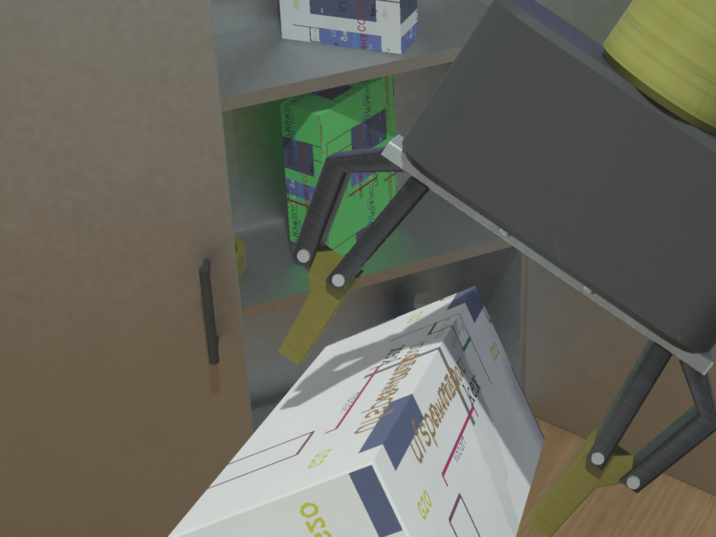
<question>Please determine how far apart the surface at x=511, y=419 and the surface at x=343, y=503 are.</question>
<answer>As the crow flies, the surface at x=511, y=419 to the surface at x=343, y=503 is 6.6 inches.</answer>
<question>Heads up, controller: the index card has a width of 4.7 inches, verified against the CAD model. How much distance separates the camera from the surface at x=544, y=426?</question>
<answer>The surface at x=544, y=426 has a depth from the camera of 79.5 inches.</answer>
